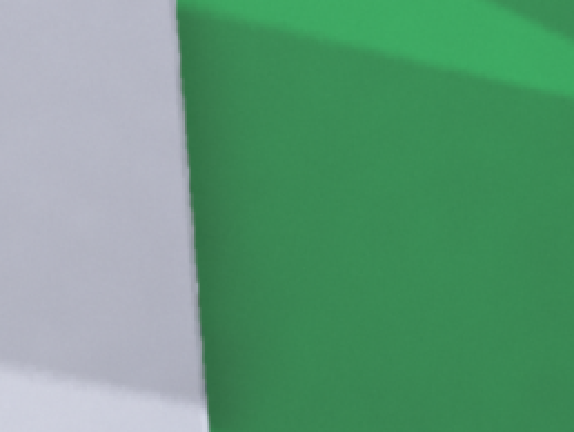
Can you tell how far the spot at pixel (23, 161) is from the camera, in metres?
0.61
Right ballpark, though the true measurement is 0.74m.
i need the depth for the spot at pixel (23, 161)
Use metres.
0.74
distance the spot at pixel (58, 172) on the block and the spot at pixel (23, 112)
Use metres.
0.02
